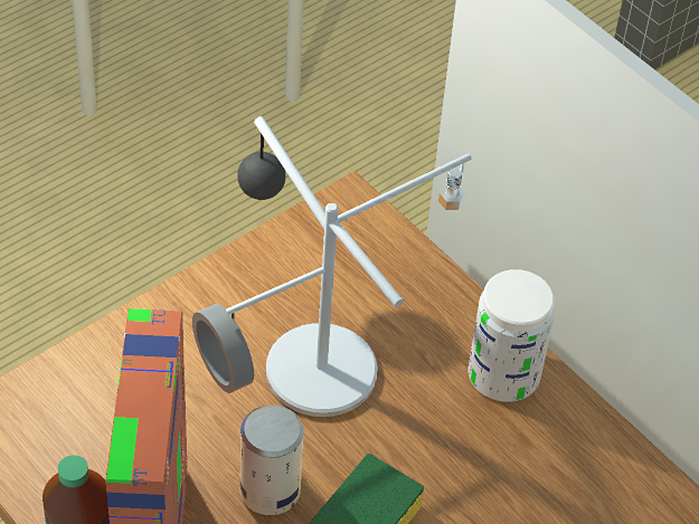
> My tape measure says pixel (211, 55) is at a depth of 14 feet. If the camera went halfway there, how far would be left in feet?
7 feet
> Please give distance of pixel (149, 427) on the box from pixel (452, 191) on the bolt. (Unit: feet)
1.9 feet
